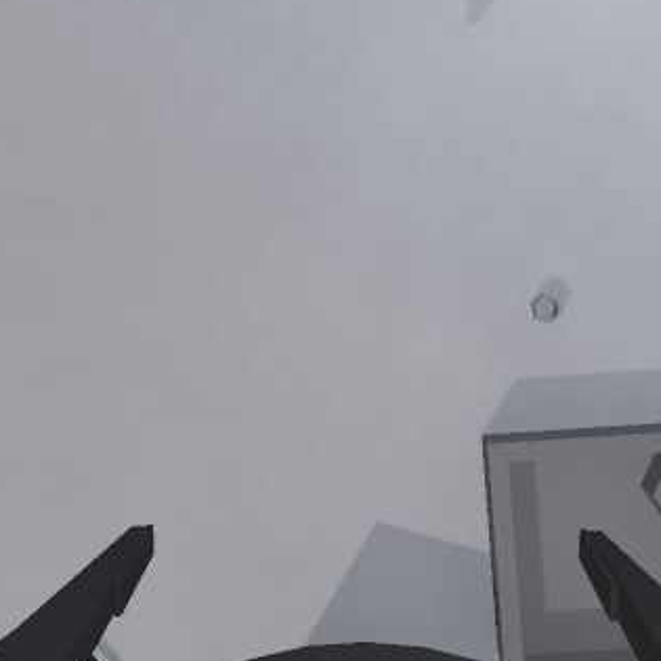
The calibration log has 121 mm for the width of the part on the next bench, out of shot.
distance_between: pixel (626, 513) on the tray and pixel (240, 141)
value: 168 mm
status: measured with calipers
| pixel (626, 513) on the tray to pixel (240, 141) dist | 168 mm |
